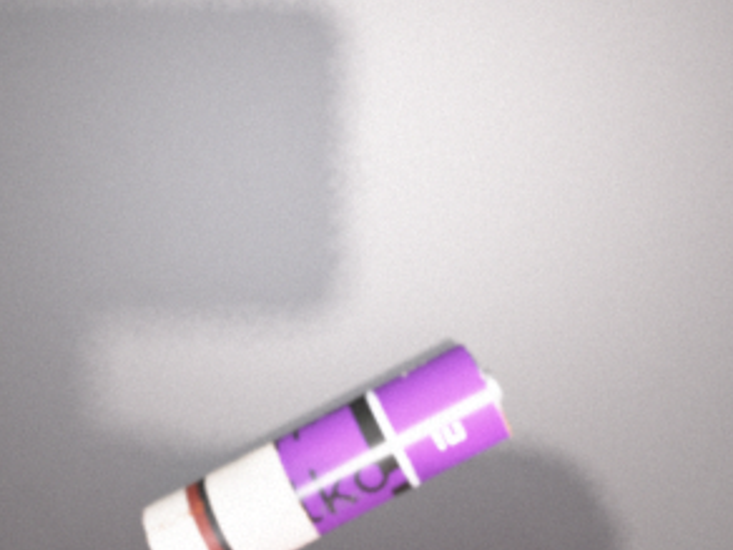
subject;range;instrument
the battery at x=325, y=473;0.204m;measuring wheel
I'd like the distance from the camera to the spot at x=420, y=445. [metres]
0.204m

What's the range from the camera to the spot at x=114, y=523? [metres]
0.219m

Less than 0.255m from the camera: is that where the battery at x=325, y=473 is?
yep

